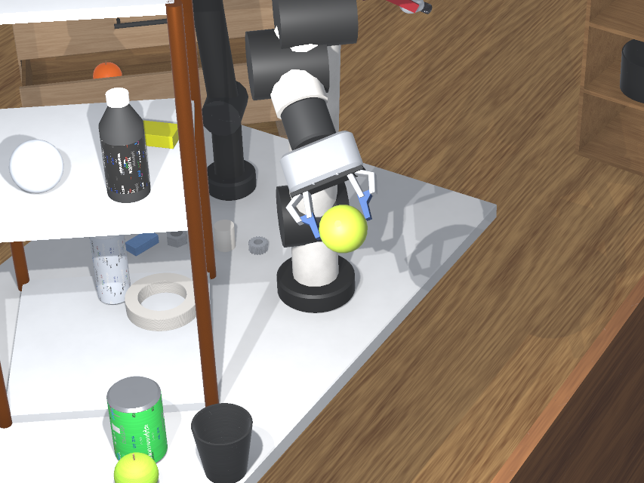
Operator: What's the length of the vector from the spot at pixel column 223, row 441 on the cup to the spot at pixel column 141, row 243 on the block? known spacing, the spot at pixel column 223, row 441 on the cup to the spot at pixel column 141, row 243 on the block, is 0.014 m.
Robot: 0.014 m can't be right. It looks like about 0.51 m.
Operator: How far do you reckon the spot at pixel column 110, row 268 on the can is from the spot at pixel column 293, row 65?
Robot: 0.51 m
